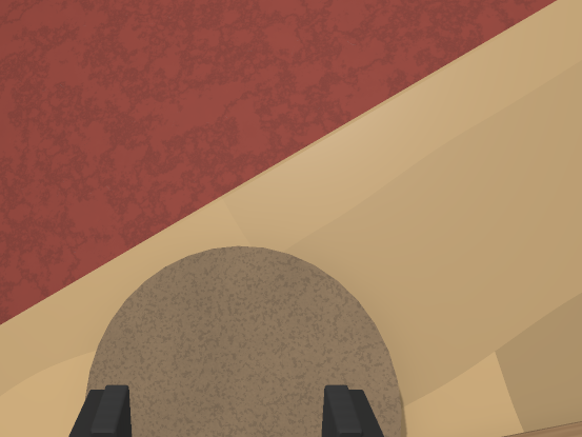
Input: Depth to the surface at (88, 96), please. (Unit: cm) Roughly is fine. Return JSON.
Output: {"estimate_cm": 132}
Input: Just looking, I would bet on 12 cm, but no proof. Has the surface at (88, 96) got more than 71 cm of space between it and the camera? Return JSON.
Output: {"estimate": true}
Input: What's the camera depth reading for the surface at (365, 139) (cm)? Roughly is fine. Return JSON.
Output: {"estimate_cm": 19}
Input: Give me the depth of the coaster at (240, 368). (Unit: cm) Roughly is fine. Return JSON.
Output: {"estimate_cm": 17}
